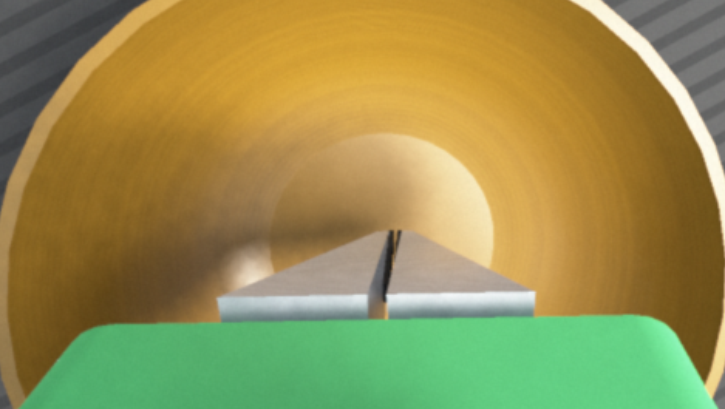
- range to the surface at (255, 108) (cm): 17
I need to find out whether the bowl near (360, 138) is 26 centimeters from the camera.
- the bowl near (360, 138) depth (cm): 18
